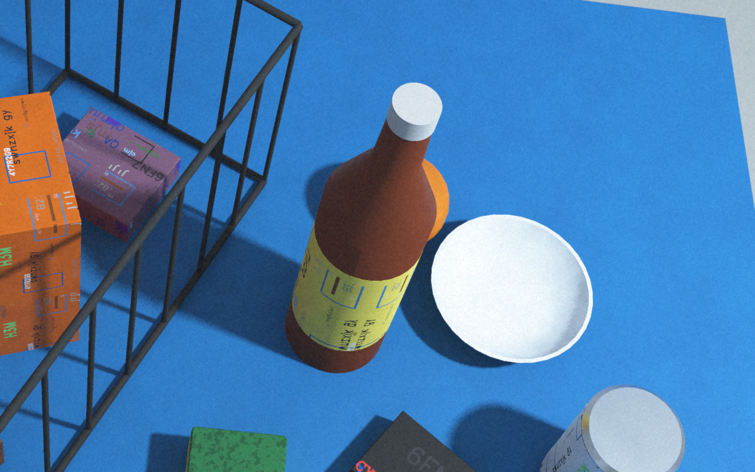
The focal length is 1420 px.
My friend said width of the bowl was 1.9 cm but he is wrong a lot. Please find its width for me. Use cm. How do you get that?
Depth ≈ 109.8 cm
Edge pixels: (437, 251), (586, 326)
Size in the image = √((586 − 437)² + (326 − 251)²) = 167 px
Real size = depth × size in the image / focal length = 109.8 × 167 / 1420 = 12.9 cm
